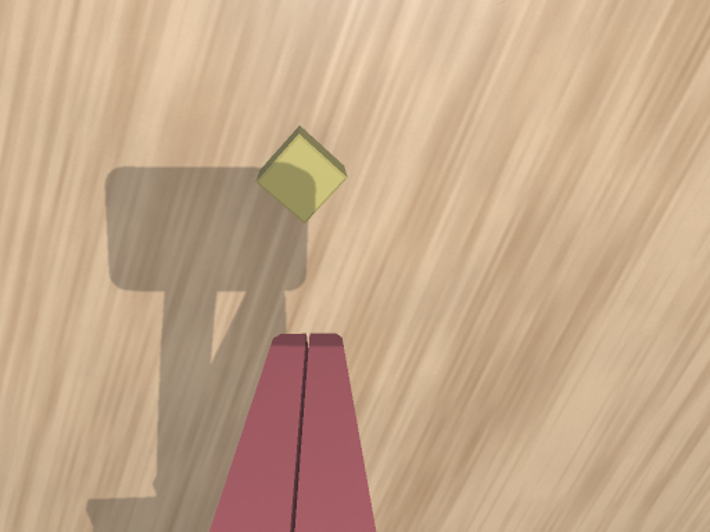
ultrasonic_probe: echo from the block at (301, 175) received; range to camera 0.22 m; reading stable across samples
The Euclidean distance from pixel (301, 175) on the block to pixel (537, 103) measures 0.096 m.
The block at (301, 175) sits 0.22 m from the camera.
